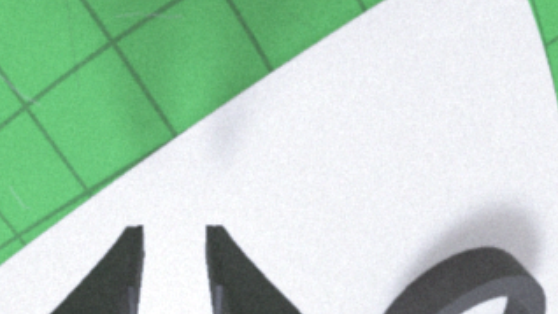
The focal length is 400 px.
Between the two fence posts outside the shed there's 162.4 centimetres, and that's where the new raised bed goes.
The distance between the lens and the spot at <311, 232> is 15.4 centimetres.
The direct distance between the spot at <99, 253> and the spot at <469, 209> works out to 15.8 centimetres.
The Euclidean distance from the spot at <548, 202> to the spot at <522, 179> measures 2.9 centimetres.
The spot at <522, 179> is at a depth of 16.7 centimetres.
